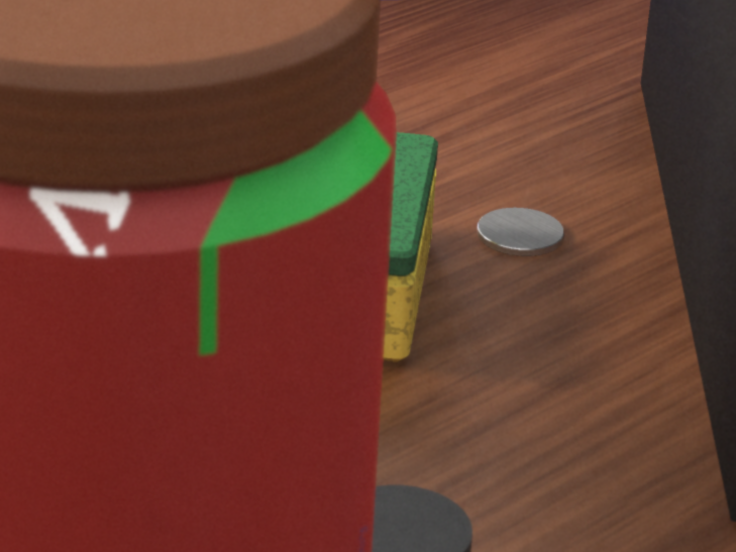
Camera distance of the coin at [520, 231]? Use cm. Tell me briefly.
The coin at [520, 231] has a depth from the camera of 50.6 centimeters.
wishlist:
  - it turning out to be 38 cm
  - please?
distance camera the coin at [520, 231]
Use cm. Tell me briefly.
Seen from the camera, the coin at [520, 231] lies at a depth of 50.6 centimeters.
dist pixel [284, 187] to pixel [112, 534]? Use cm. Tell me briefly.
The segment joining pixel [284, 187] and pixel [112, 534] has a length of 4.6 centimeters.
